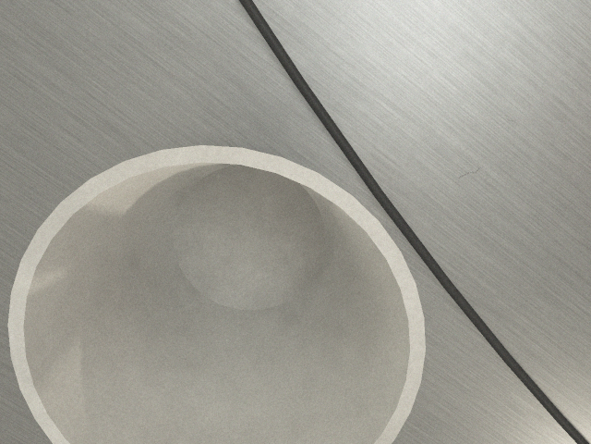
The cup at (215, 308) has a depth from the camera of 174 mm.
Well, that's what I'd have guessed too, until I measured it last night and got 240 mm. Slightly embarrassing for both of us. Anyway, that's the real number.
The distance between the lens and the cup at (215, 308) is 240 mm.
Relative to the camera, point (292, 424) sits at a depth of 176 mm.
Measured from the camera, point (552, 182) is 235 mm away.
